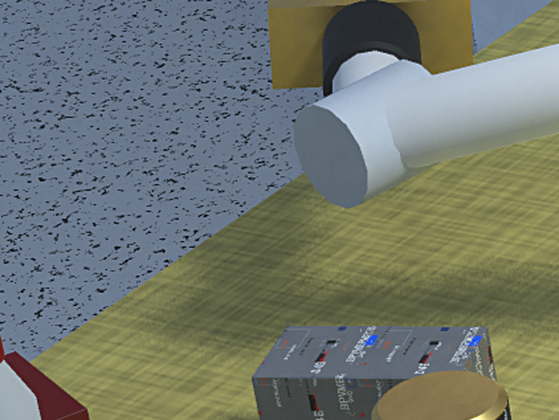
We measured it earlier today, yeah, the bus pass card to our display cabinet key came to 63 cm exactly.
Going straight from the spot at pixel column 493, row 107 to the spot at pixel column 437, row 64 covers 21 cm.
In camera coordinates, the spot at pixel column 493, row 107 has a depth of 245 cm.
